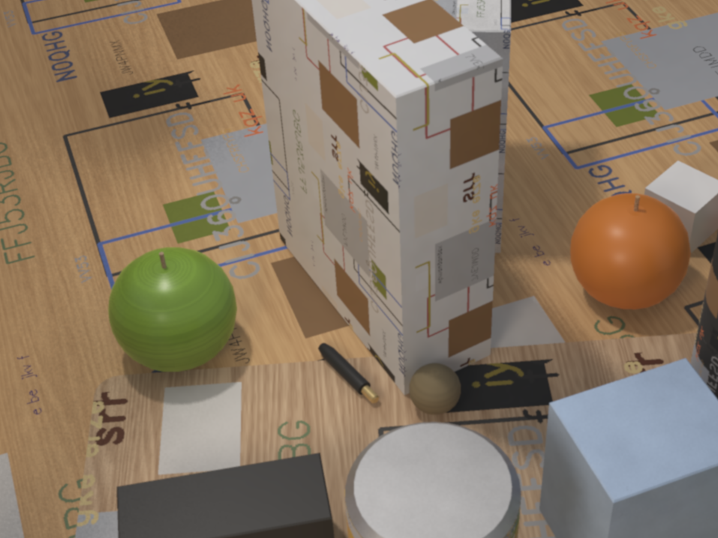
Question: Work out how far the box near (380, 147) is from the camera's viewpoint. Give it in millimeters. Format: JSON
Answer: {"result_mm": 590}

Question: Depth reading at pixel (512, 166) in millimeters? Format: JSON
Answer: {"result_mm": 839}

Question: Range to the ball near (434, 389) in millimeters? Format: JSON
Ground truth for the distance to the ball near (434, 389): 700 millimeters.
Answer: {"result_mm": 700}

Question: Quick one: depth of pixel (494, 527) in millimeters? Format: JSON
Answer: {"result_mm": 525}

